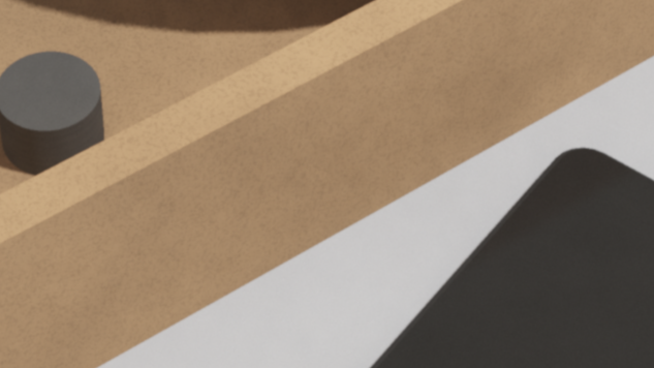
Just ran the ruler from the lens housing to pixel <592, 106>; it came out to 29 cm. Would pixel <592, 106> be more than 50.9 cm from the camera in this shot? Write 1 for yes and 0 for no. 0
